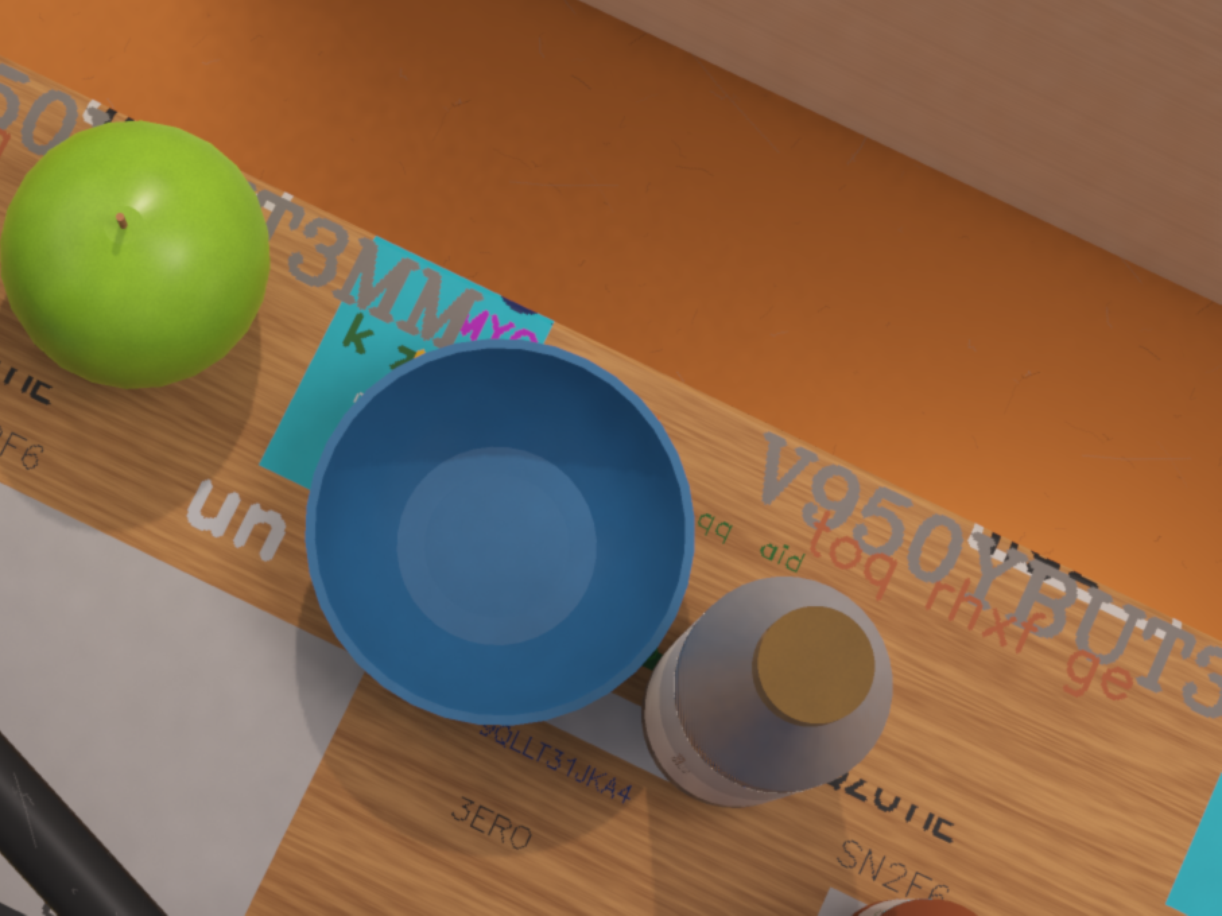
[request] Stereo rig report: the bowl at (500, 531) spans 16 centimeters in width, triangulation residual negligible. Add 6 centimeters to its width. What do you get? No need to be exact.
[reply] 22 centimeters
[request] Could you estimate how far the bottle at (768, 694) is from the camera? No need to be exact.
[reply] 94 centimeters
